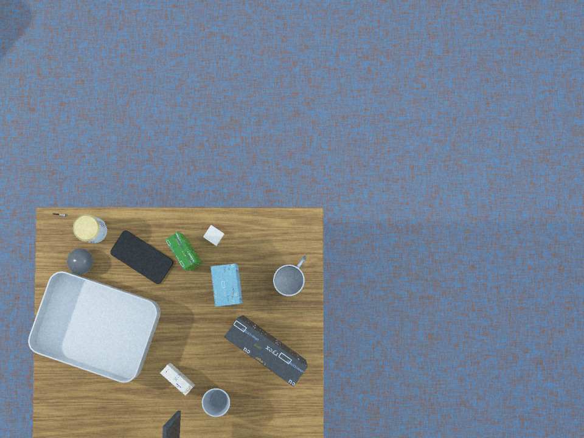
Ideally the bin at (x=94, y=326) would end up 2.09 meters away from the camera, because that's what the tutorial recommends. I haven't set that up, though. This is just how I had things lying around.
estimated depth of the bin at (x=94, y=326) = 2.82 meters
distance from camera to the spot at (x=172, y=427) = 2.5 meters
